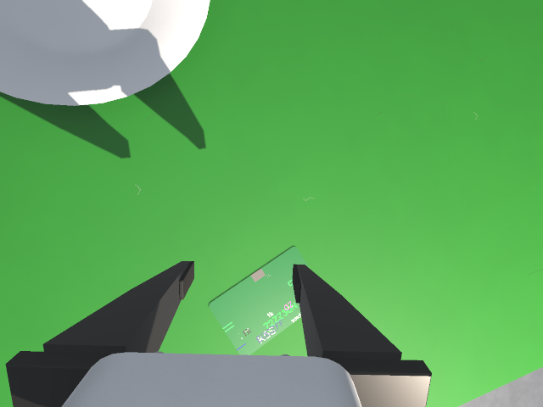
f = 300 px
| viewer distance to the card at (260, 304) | 25 cm |
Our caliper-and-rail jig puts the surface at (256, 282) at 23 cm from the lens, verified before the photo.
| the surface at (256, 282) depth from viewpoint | 23 cm |
